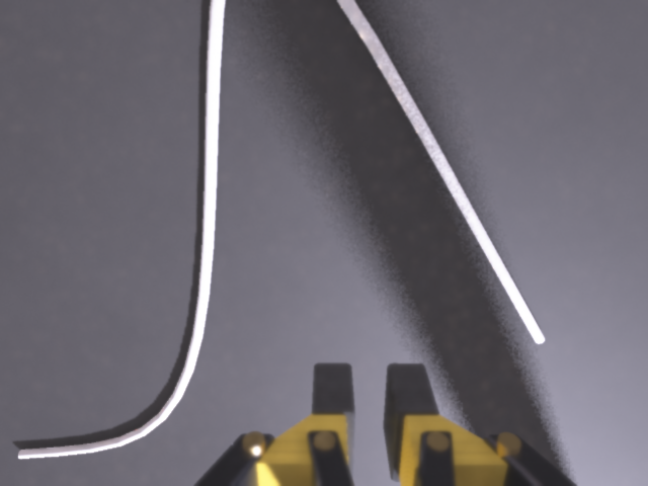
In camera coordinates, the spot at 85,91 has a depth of 7 inches.
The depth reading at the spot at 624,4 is 7 inches.
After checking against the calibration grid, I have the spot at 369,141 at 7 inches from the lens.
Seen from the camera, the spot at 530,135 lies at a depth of 7 inches.
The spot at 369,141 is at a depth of 7 inches.
